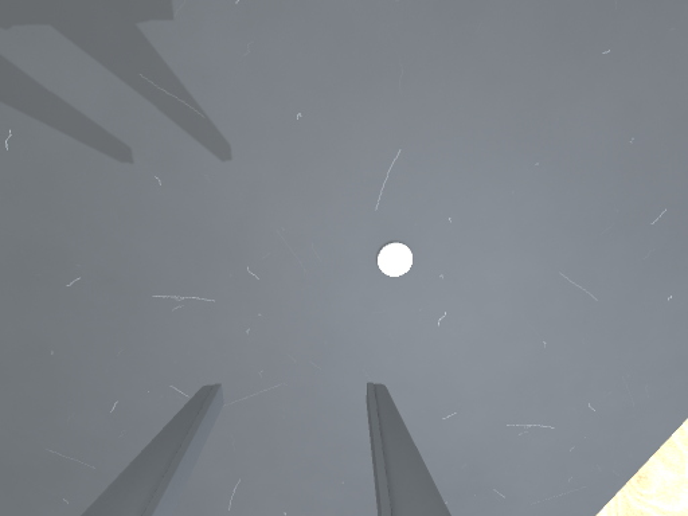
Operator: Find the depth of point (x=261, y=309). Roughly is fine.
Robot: Somewhere near 0.2 metres.
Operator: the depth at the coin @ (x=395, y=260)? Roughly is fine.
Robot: Looks like 0.19 metres.
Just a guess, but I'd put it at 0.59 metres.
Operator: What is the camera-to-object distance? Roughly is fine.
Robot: It's about 0.19 metres away.
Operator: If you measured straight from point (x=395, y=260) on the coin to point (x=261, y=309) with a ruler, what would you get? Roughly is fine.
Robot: 0.09 metres
